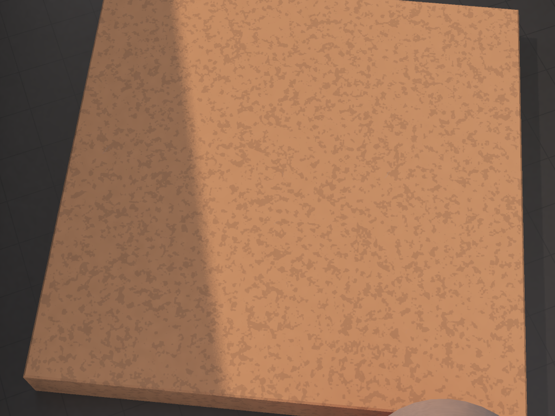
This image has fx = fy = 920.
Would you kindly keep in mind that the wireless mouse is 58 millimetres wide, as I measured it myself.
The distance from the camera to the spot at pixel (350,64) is 420 millimetres.
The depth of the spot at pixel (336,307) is 371 millimetres.
